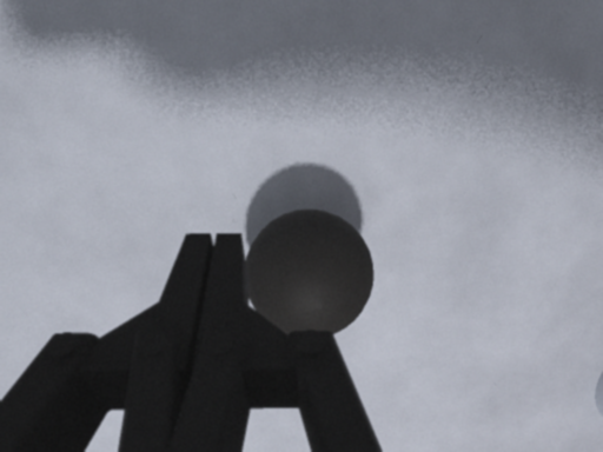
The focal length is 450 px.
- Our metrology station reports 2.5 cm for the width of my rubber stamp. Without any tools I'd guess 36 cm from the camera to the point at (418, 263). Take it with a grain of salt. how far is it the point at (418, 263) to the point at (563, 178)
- 9.9 cm
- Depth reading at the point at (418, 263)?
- 27.8 cm
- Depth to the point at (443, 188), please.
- 26.2 cm
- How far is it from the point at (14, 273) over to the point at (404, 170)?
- 22.6 cm
